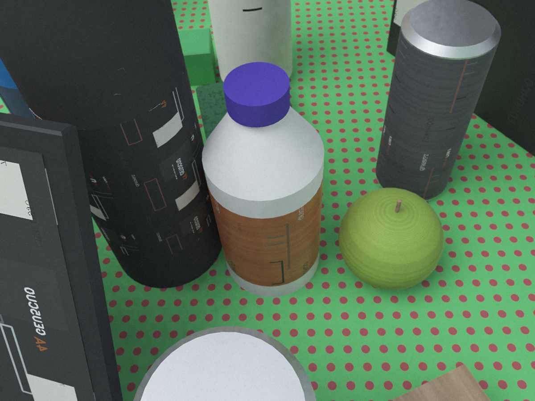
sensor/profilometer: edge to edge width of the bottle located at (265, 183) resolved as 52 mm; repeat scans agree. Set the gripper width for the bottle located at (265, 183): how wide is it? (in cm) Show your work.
Actual size = 5.2 cm (as stated)
Answer: 5.2 cm
